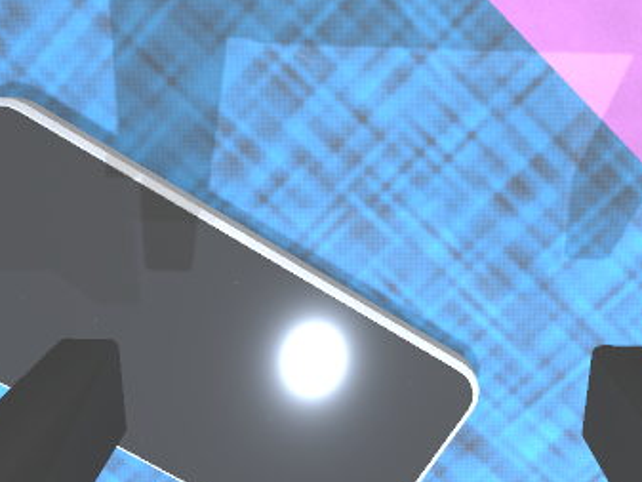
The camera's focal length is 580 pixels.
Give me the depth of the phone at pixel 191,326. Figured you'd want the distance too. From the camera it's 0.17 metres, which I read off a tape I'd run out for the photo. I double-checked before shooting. 0.17 metres
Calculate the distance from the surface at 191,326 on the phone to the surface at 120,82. about 0.071 metres
